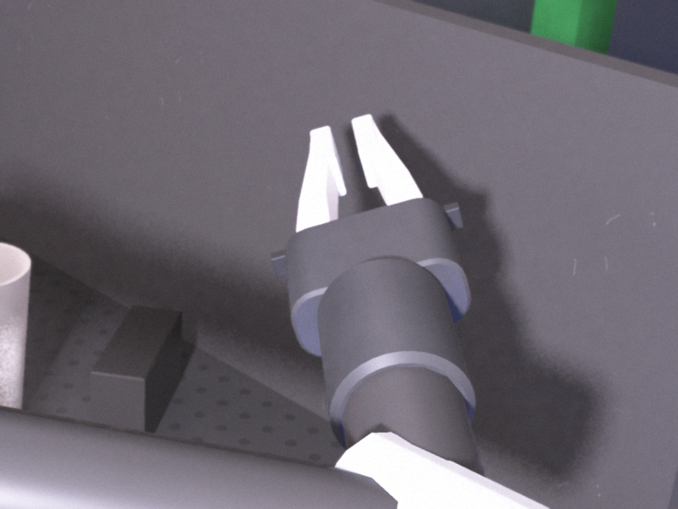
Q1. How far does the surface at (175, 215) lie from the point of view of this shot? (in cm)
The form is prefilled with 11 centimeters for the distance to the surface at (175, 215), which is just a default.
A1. roughly 87.5 centimeters

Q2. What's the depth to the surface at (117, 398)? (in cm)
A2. roughly 76 centimeters

